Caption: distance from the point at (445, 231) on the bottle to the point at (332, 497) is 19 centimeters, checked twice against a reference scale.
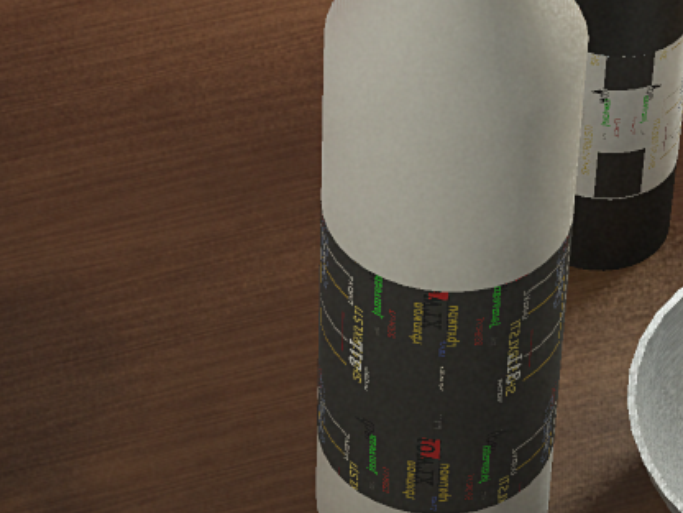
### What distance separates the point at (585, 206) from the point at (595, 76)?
It comes to 8 centimeters.

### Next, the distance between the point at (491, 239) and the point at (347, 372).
11 centimeters

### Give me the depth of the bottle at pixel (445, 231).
139 centimeters from the camera.

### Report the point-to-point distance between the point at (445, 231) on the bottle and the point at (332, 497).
I get 19 centimeters.

